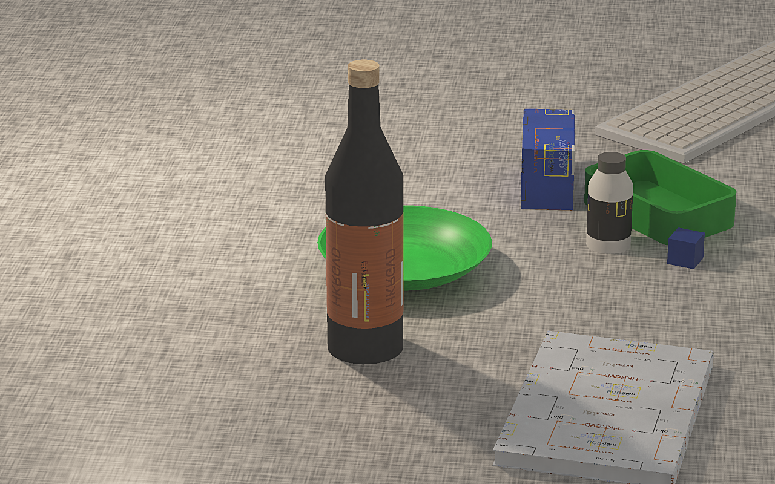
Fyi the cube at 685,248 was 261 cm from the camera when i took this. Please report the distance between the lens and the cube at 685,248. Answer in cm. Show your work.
Distance from the camera ≈ 261.0 cm (given)
There's nothing to calculate: the depth is 261.0 cm.
